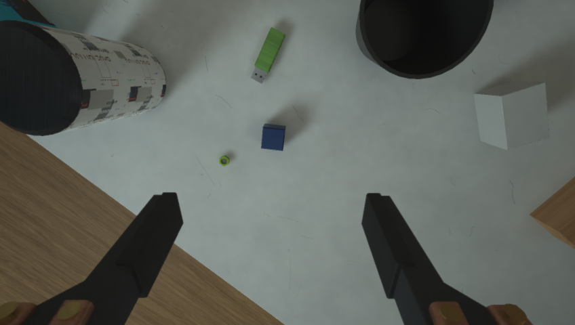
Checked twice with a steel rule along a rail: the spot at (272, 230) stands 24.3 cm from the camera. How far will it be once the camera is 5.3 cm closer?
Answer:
19 cm.
